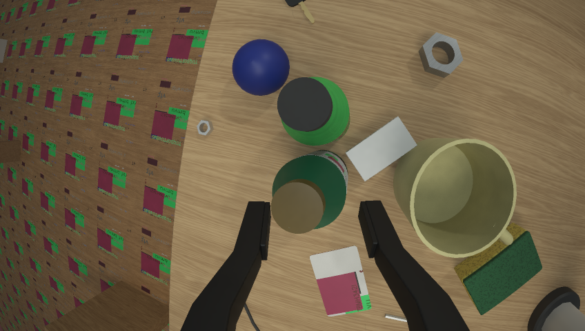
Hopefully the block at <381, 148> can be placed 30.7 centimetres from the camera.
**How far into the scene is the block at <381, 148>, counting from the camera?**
about 25.9 centimetres

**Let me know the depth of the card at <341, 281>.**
about 30.1 centimetres

